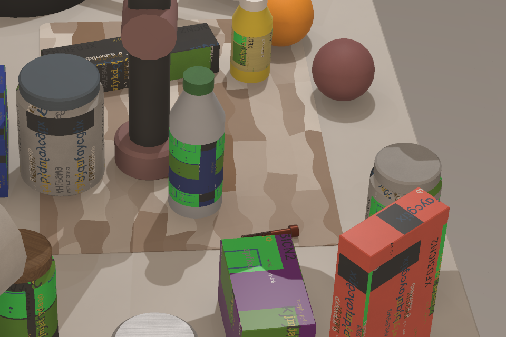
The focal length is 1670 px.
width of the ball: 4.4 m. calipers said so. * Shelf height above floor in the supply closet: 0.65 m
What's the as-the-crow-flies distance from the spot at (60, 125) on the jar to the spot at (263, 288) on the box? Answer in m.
0.28 m

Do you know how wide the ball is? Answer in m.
4.4 m can't be right. It looks like about 0.07 m.

